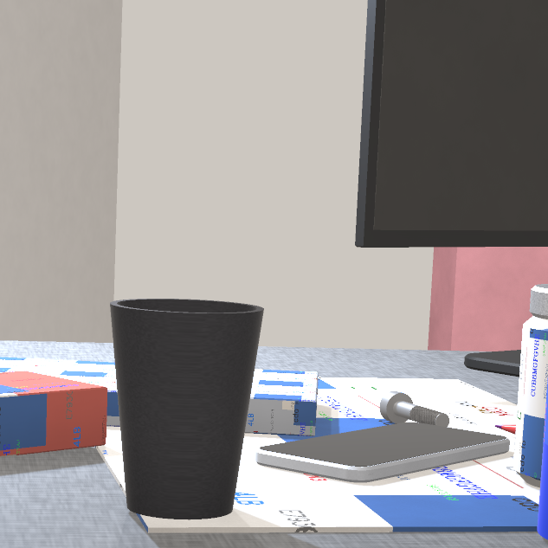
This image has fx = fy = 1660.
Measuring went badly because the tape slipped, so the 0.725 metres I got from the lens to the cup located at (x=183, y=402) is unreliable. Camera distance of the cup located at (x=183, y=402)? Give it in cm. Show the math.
Physical size ≈ 5.6 cm
Edges: (119, 409), (248, 409)
Size in the image = 248 - 119 = 129 px
Distance from the camera = focal length · physical size / size in the image = 1660 · 5.6 / 129 = 72.1 cm
